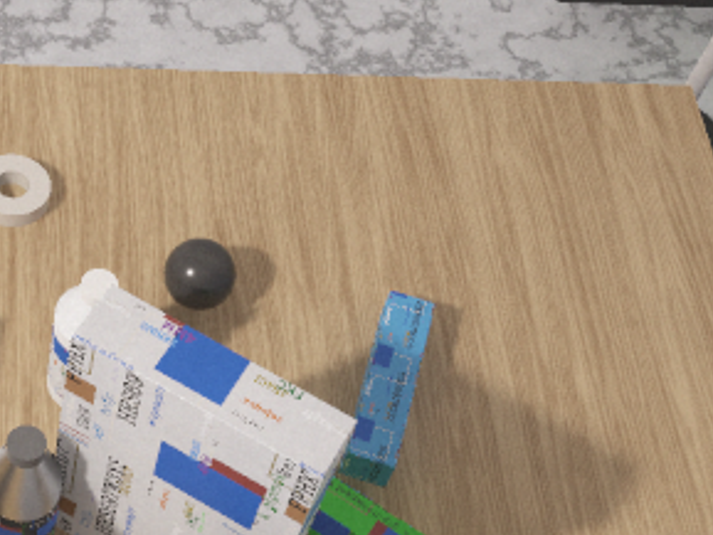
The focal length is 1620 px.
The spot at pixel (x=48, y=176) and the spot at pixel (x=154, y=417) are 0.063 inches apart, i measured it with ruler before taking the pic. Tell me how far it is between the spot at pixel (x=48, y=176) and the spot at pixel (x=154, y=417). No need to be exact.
I think there's been a mix-up: it looks like 18 inches, not 0.063 inches.
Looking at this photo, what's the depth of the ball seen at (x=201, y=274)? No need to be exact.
57 inches, roughly.
